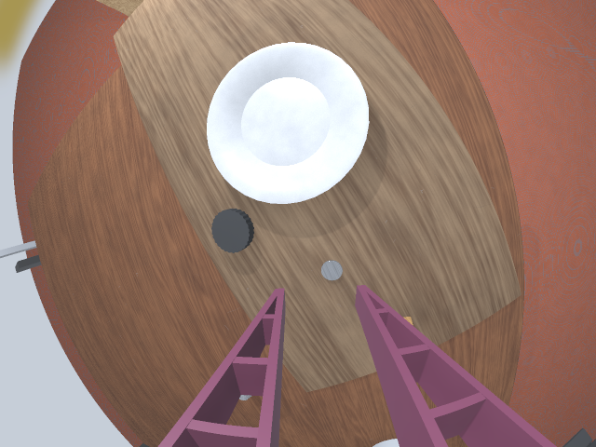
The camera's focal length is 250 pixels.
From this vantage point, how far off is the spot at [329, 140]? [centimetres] Approx. 21.5 centimetres
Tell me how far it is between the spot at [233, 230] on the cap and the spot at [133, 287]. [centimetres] Approx. 23.7 centimetres
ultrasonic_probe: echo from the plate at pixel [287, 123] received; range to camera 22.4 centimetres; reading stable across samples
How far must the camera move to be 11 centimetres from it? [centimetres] 11.4 centimetres
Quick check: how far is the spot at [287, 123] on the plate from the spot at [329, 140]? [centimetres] Approx. 4.4 centimetres
